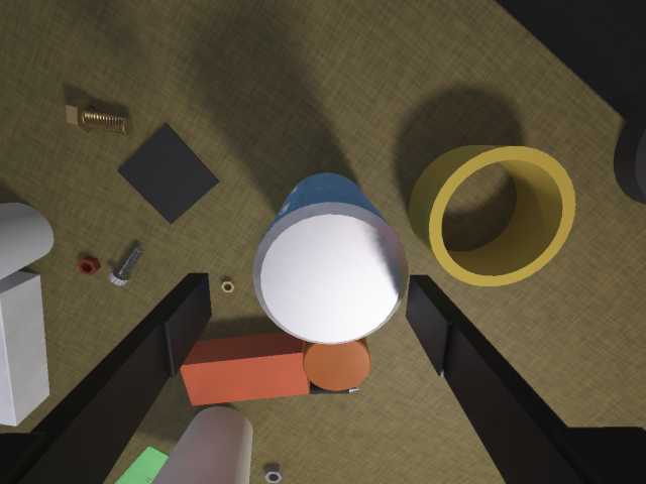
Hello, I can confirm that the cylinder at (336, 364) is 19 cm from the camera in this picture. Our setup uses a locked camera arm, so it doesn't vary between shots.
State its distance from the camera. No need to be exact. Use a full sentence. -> Along the camera's viewing axis, the cylinder at (336, 364) is 19 cm out.
